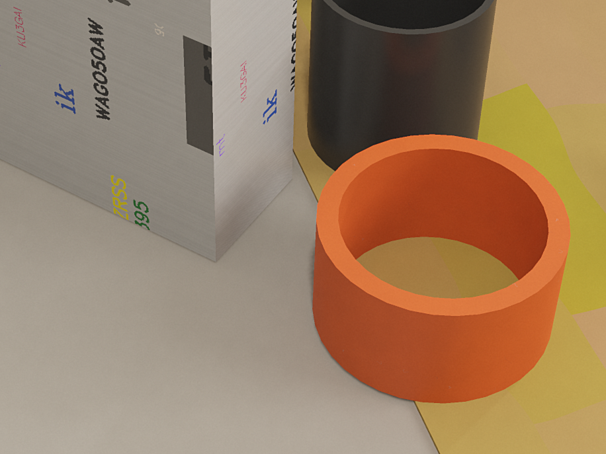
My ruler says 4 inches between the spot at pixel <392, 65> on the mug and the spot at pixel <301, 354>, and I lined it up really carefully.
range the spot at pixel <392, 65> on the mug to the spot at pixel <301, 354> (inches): 4
